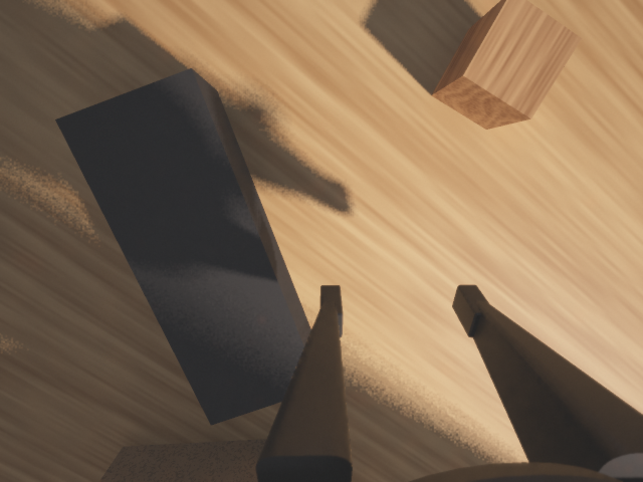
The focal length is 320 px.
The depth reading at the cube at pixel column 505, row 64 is 10 centimeters.
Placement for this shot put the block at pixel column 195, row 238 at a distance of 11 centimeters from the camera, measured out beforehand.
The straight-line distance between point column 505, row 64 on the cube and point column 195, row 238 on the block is 12 centimeters.
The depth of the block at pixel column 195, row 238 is 11 centimeters.
